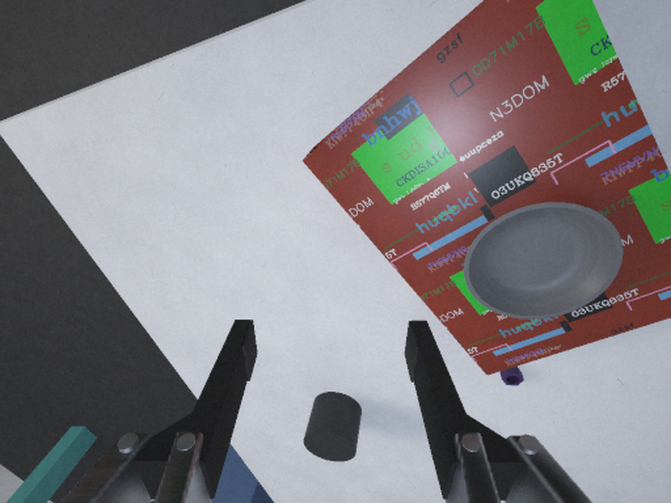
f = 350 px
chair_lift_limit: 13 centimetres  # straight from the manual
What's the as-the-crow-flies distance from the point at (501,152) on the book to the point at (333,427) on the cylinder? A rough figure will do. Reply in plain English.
Roughly 30 centimetres in a straight line.
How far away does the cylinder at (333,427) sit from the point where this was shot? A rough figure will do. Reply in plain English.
Maybe 35 centimetres.
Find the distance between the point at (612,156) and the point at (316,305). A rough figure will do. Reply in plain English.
About 23 centimetres apart.
